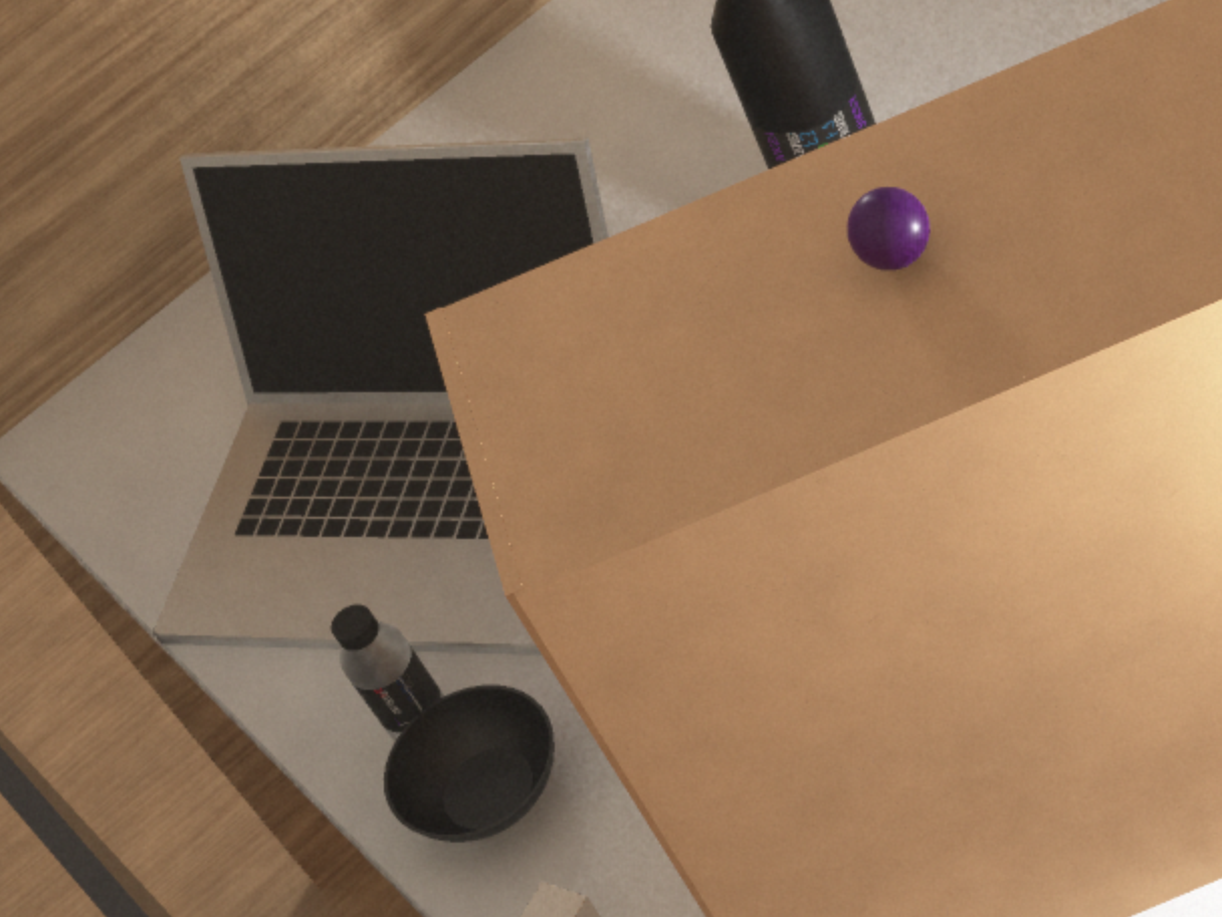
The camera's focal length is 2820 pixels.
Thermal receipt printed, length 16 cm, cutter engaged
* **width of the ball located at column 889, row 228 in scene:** 4 cm
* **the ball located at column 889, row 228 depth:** 142 cm
